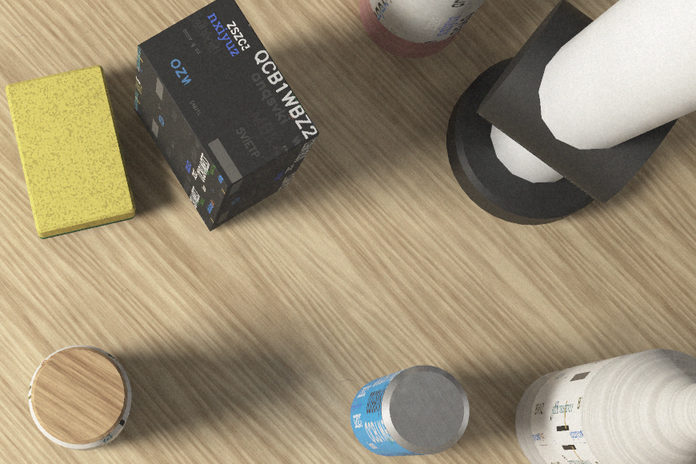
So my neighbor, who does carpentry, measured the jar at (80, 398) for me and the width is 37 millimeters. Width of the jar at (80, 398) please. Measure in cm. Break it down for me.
True span = 3.7 cm (given)
There's nothing to calculate: the width is 3.7 cm.
